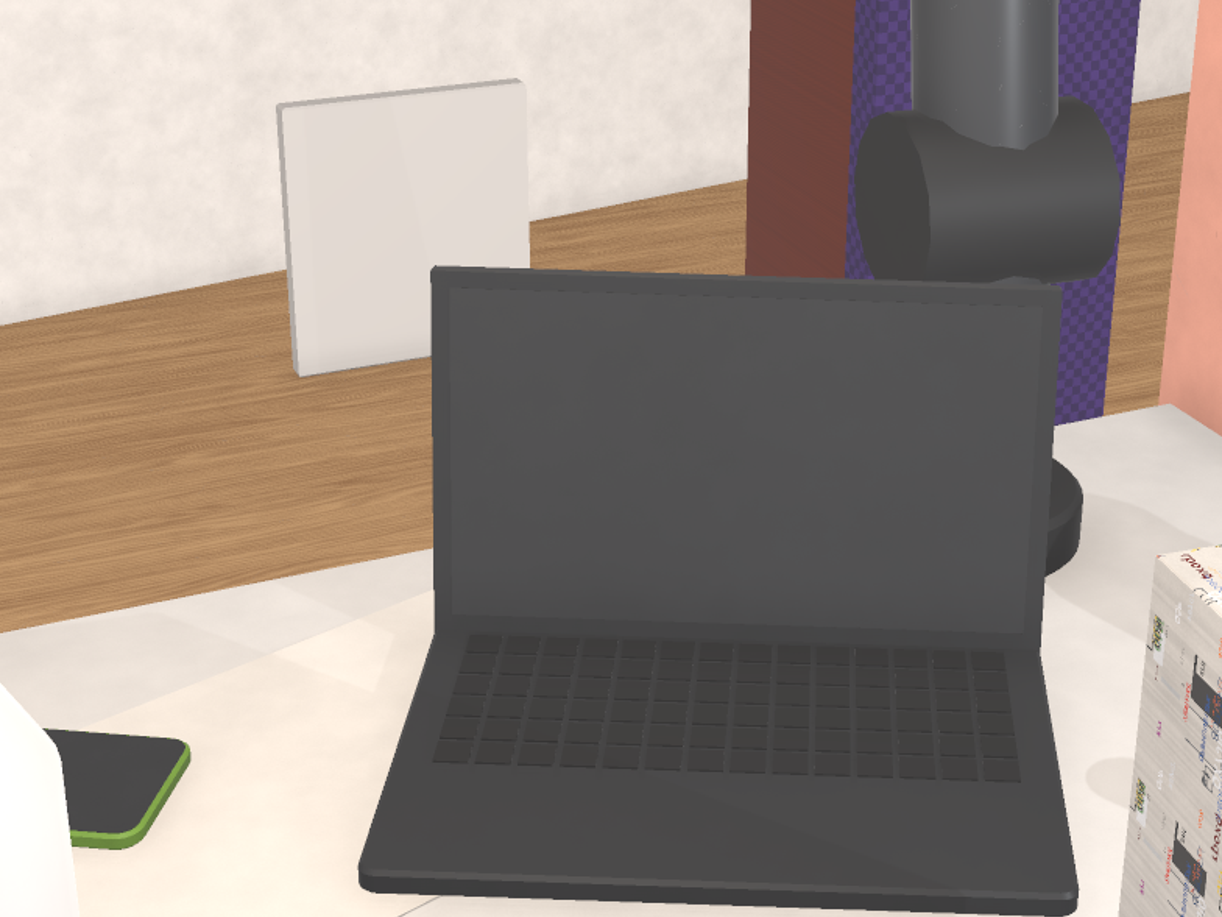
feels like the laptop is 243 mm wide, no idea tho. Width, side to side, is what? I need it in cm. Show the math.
Depth ≈ 108.8 cm
Edges: (434, 579), (1043, 600)
Span in the image = sqrt((1043 - 434)^2 + (600 - 579)^2) = 609 px
Focal length ≈ 2210 px
True span = depth * span in the image / focal length = 108.8 * 609 / 2210 = 30.0 cm
